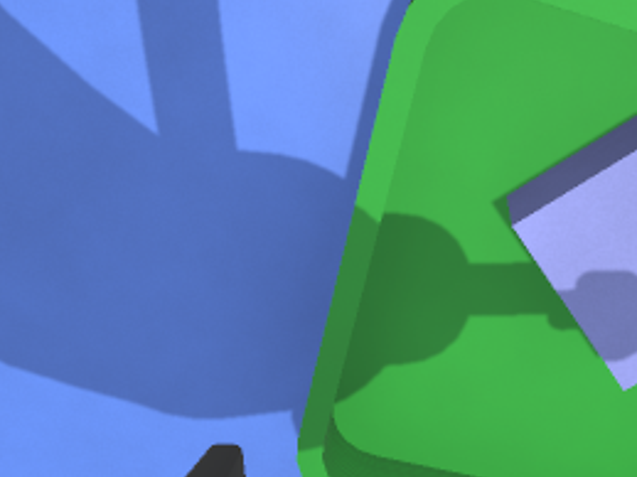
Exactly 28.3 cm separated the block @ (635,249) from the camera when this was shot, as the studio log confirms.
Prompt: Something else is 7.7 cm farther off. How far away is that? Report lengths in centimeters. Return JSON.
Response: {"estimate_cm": 36}

